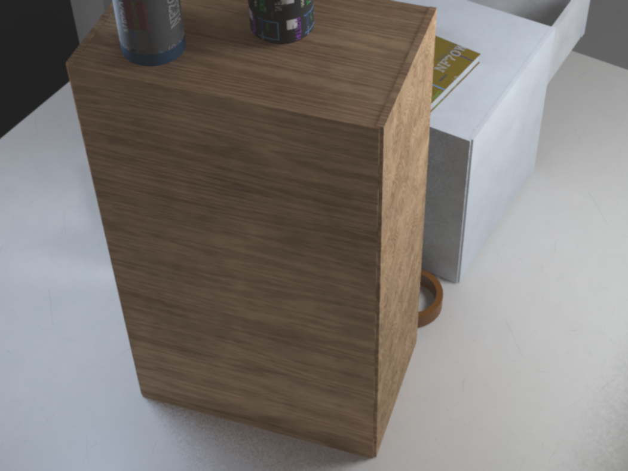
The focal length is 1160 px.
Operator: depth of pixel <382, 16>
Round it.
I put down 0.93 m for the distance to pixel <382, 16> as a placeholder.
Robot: 1.21 m
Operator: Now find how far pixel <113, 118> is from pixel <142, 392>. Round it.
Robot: 0.5 m
